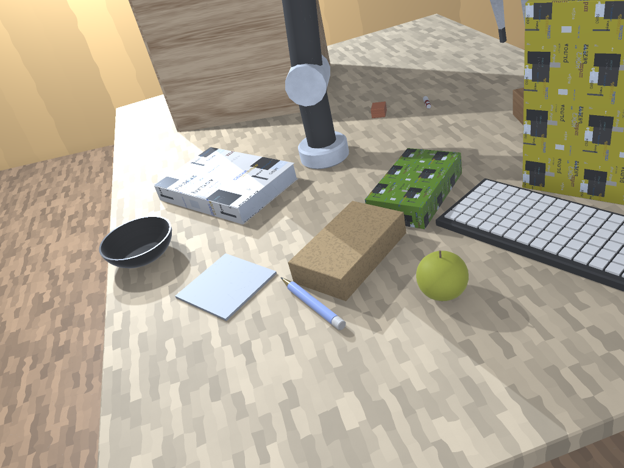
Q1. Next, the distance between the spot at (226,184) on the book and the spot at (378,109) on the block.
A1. 37.5 cm

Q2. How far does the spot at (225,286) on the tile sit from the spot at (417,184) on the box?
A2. 32.7 cm

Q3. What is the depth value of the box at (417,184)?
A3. 85.5 cm

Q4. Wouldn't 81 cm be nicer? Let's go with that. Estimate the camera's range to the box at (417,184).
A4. 85.5 cm

